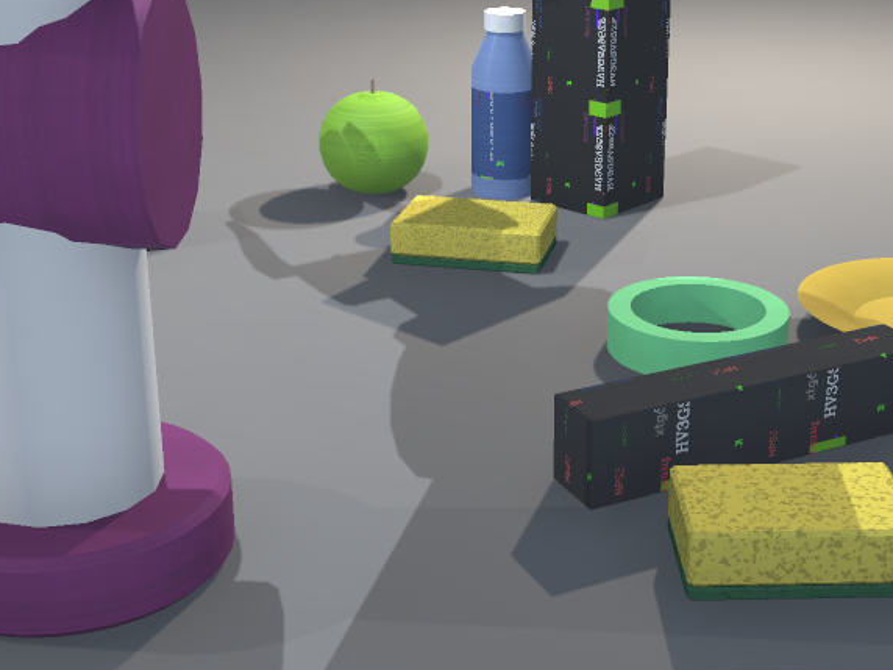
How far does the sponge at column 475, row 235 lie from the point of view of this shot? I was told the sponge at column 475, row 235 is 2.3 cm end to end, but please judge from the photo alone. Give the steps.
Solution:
Real size: about 10.7 cm
Edges: (390, 229), (555, 240)
Size in the image = sqrt((555 - 390)^2 + (240 - 229)^2) = 165 px
Focal length: about 1530 px
Depth = focal length * real size / size in the image = 1530 * 10.7 / 165 = 99.2 cm
